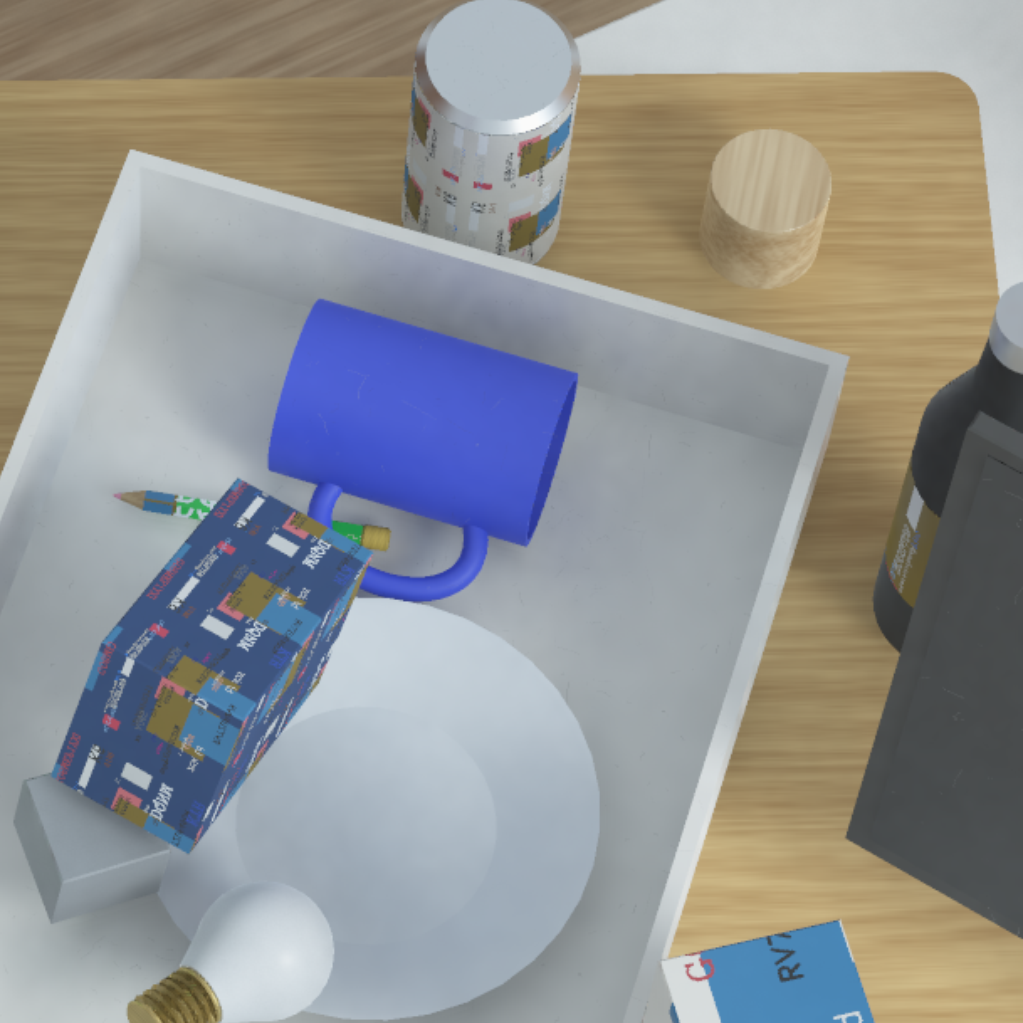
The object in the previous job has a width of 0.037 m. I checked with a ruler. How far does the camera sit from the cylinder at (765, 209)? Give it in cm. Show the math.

True size ≈ 4.9 cm
Opposite edges: (706, 195), (824, 222)
Size in pixels = √((824 - 706)² + (222 - 195)²) = 121 px
Focal length ≈ 5180 px
Distance = focal length · true size / size in pixels = 5180 · 4.9 / 121 = 209.8 cm
